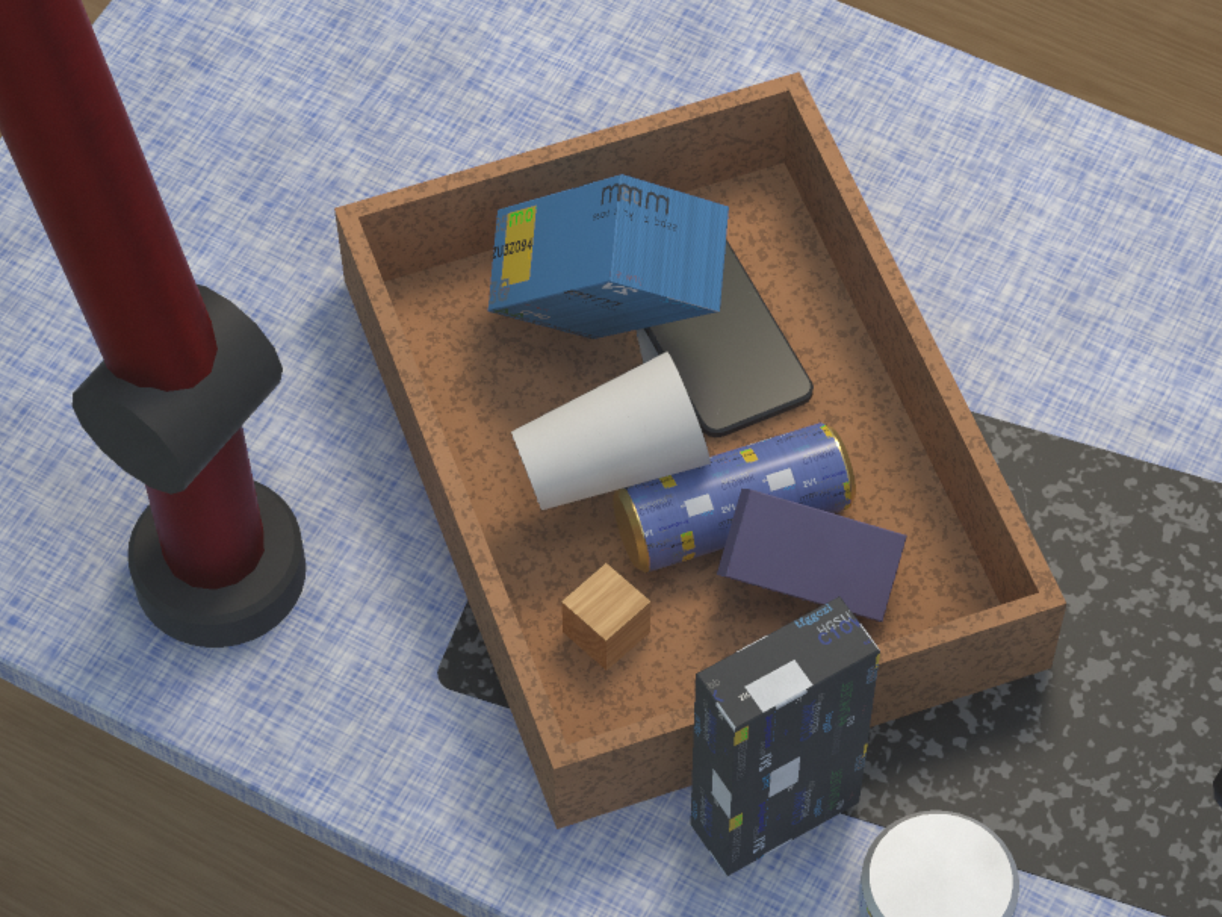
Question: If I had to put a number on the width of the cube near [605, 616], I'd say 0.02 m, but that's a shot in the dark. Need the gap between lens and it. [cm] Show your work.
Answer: True span ≈ 4.5 cm
Endpoints: (578, 588), (634, 644)
Apparent span = √((634 - 578)² + (644 - 588)²) = 79 px
Focal length ≈ 3110 px
Distance from the camera = focal length · true span / apparent span = 3110 · 4.5 / 79 = 177.2 cm
